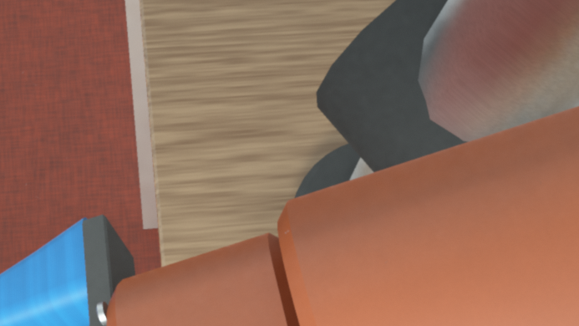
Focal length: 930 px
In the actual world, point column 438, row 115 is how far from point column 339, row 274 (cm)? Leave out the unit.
21
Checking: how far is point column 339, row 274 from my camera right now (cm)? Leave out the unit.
16.1
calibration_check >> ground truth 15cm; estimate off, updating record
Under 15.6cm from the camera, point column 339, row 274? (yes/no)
yes
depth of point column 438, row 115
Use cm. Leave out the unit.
33.8
